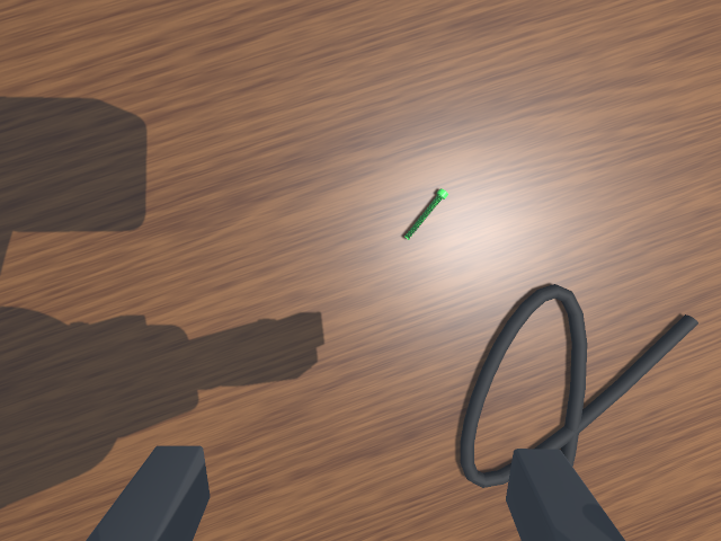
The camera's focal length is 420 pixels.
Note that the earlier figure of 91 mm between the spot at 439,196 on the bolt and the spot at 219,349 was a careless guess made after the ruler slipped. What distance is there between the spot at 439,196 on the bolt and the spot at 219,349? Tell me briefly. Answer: Somewhere around 122 mm.
